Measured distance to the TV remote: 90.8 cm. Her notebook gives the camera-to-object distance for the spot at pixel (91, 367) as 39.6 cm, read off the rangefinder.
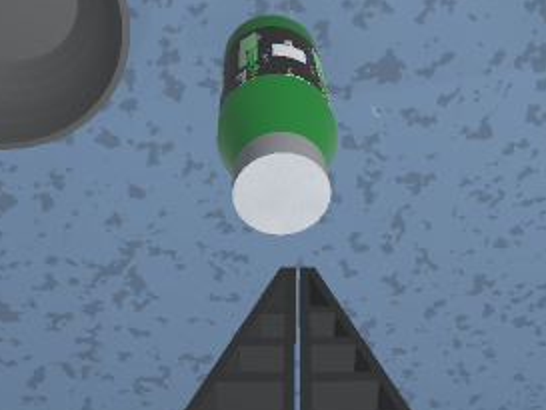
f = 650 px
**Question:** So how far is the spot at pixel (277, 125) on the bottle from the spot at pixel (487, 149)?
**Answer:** About 15.7 cm.

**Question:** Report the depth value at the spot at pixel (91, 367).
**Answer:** 39.6 cm.

